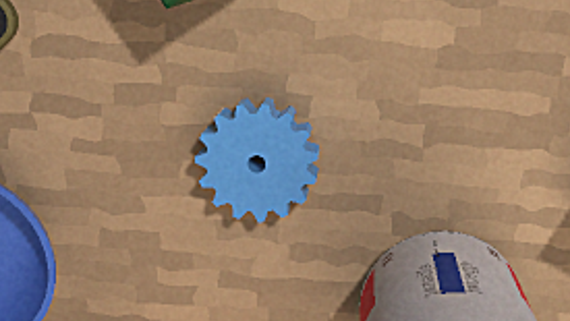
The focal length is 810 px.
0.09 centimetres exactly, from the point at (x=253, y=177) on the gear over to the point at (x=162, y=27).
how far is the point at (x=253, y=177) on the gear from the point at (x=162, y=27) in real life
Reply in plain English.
I think there's been a mix-up: it looks like 7.3 centimetres, not 0.09 centimetres.

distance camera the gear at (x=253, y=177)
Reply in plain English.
The gear at (x=253, y=177) sits about 34.4 centimetres away.

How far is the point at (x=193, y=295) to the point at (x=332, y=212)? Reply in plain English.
roughly 7.6 centimetres

